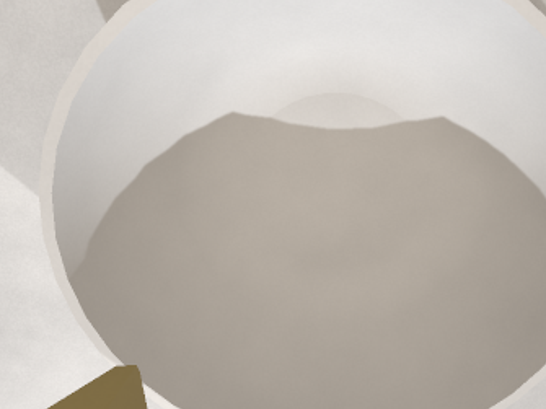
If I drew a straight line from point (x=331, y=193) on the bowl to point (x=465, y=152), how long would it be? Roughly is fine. 4 cm
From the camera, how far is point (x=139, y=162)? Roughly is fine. 18 cm
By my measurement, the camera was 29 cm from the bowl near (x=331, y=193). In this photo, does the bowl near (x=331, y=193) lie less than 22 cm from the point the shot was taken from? no
